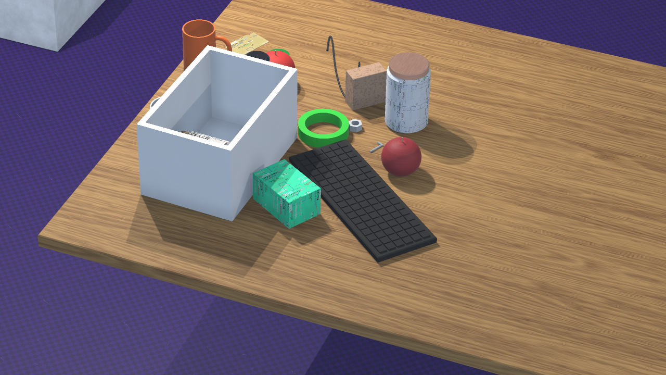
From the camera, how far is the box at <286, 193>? Roughly 3.69 m
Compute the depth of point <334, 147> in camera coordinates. Roughly 3.89 m
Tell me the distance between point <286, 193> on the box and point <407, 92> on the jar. Roughly 0.37 m
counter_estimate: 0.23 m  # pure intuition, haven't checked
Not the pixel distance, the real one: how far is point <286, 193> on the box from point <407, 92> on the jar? Roughly 0.37 m
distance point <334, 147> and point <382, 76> Roughly 0.21 m
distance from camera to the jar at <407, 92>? Roughly 3.89 m
